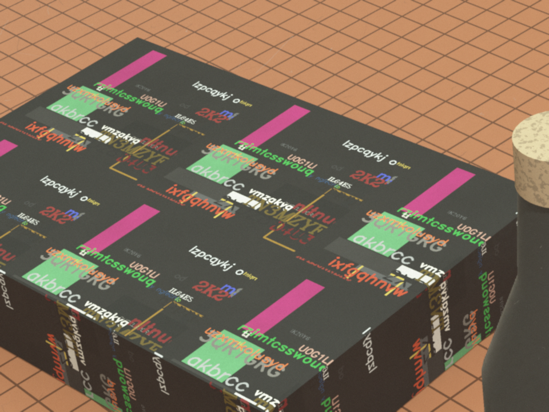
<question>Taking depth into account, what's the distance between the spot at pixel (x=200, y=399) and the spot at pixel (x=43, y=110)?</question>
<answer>It's about 24.7 cm.</answer>
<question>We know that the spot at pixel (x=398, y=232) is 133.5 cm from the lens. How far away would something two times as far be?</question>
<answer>That comes to 267 cm.</answer>
